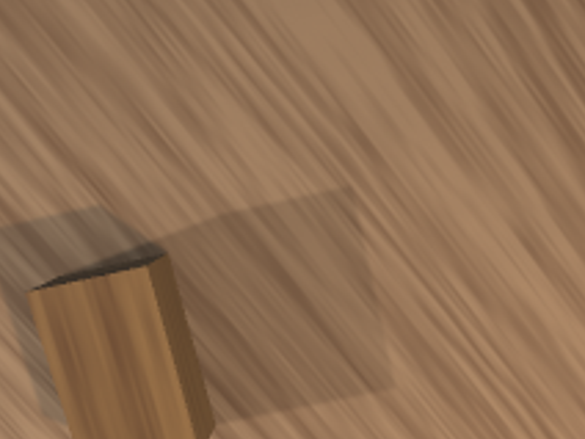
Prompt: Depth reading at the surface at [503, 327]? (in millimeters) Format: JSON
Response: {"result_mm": 306}

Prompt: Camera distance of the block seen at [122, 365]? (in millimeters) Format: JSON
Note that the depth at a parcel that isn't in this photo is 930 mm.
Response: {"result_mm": 292}

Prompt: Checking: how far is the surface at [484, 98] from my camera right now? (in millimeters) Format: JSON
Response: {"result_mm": 296}

